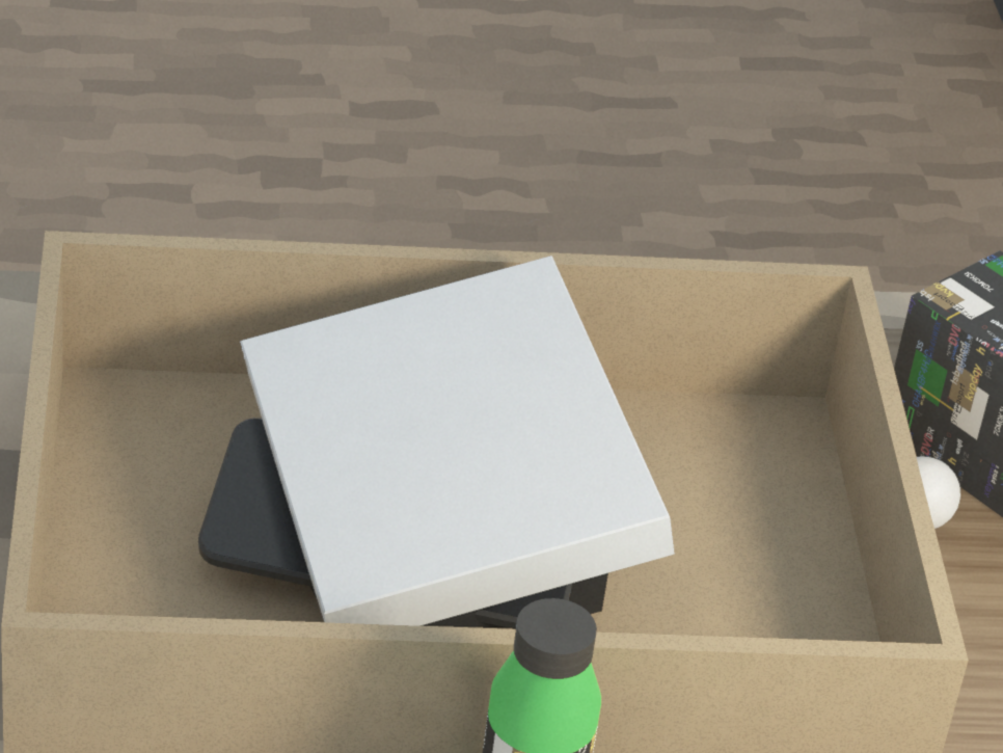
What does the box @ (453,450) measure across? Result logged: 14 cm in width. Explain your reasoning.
Physical size ≈ 14.0 cm (given)
No estimate is needed, so the answer is 14.0 cm.
